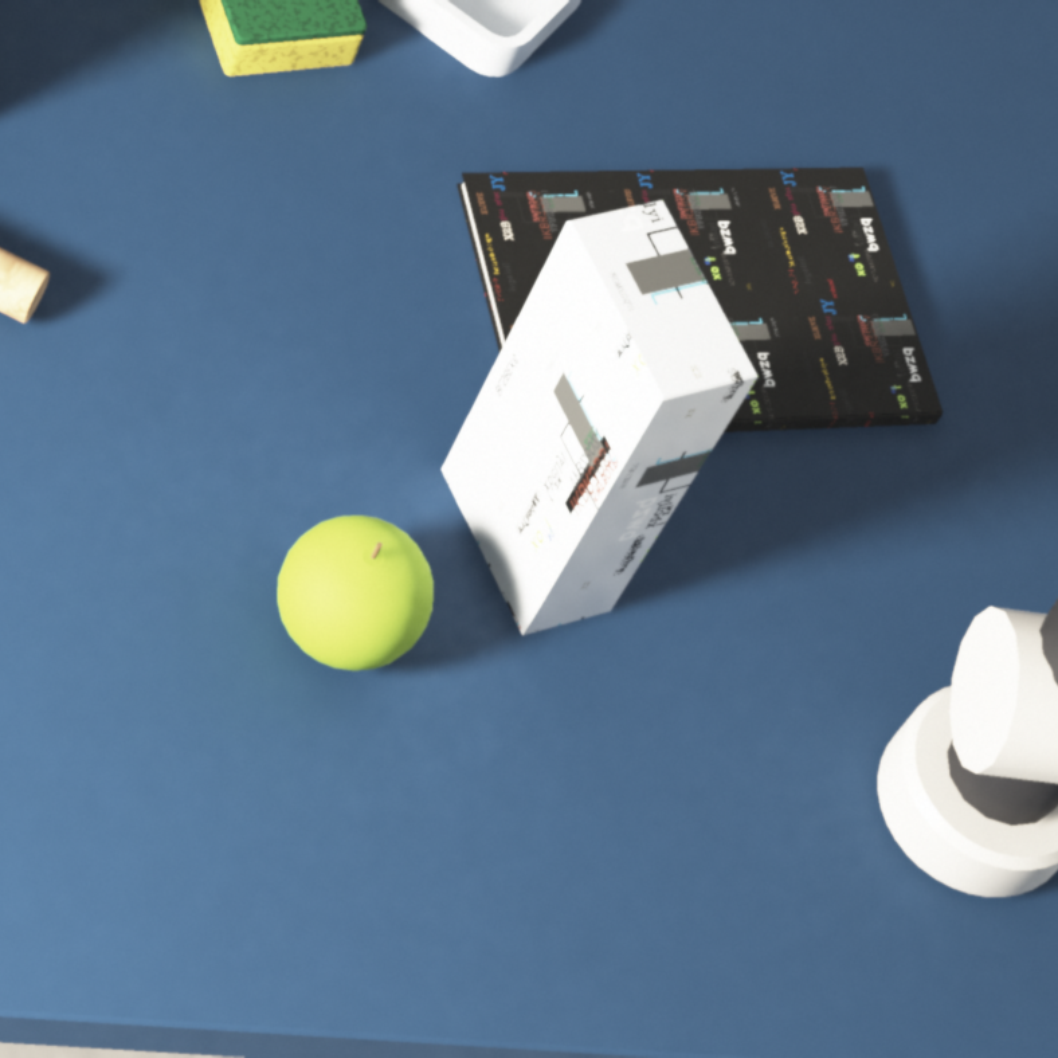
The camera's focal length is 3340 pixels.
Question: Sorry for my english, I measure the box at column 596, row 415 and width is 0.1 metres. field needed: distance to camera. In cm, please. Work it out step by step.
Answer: Real span ≈ 10.0 cm, as given
Edge pixels: (498, 358), (692, 480)
Apparent span = √((692 − 498)² + (480 − 358)²) = 229 px
Depth = focal length × real span ÷ apparent span = 3340 × 10.0 ÷ 229 = 145.9 cm
